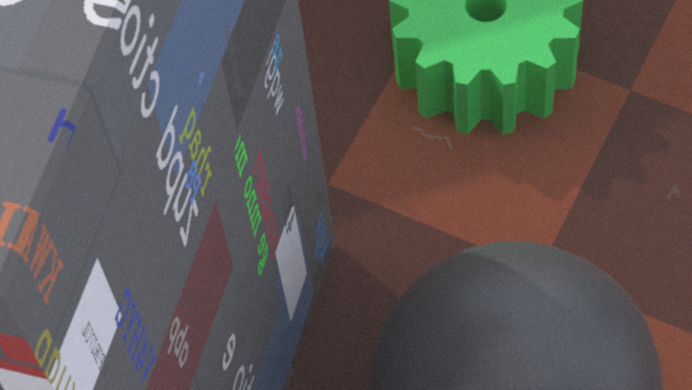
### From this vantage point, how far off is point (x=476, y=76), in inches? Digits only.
10.2

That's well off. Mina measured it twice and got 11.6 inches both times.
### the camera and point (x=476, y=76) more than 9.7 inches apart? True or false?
True

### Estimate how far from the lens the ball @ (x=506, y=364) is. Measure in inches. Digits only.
9.3

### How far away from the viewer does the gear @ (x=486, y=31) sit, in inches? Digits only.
11.7

